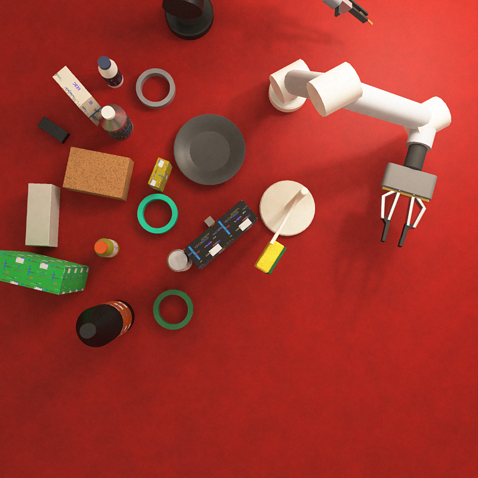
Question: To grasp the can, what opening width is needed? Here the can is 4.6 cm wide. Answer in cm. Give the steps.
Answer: Real span: about 4.6 cm (as stated)
Answer: 4.6 cm
